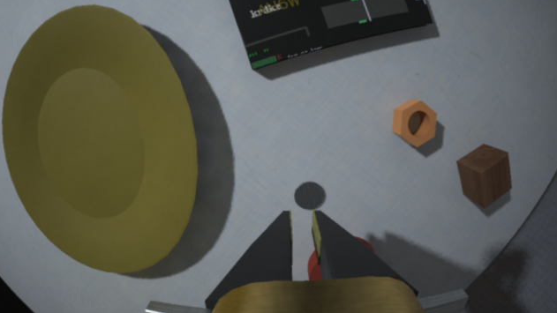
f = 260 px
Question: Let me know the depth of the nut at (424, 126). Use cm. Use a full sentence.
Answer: The z-distance from the camera to the nut at (424, 126) is 19.1 centimeters.

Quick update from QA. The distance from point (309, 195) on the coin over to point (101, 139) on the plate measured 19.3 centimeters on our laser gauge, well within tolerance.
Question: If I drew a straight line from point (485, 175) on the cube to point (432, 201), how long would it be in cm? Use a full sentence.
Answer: The distance from point (485, 175) on the cube to point (432, 201) is 6 centimeters.

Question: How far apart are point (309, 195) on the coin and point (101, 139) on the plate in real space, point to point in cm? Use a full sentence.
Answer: Going straight from point (309, 195) on the coin to point (101, 139) on the plate covers 19.3 centimeters.

